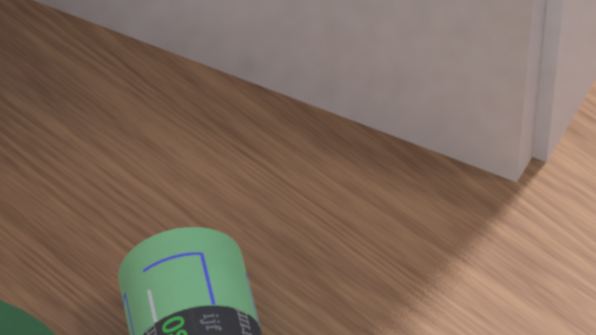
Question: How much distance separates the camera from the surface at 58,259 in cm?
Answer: The depth of the surface at 58,259 is 50.4 cm.

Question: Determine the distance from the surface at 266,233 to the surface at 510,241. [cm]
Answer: Taking depth into account, the surface at 266,233 and the surface at 510,241 are 5.3 cm apart.

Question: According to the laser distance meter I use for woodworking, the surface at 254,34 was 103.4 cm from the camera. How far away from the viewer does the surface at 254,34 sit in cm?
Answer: Along the camera's viewing axis, the surface at 254,34 is 103.4 cm out.

